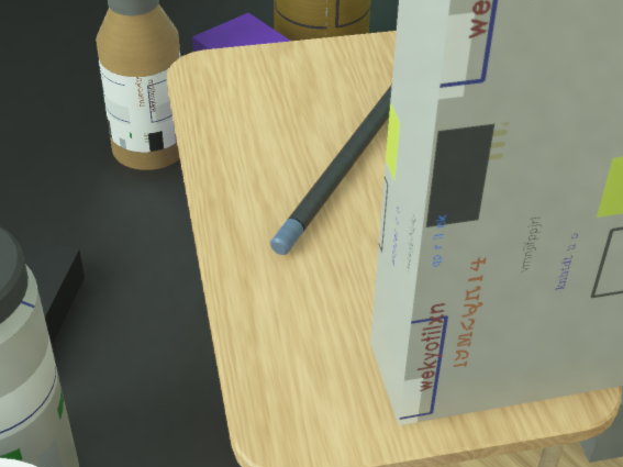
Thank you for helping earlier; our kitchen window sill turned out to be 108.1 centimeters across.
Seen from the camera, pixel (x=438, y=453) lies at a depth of 34.7 centimeters.
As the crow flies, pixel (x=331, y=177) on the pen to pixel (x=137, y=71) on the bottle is 23.1 centimeters.
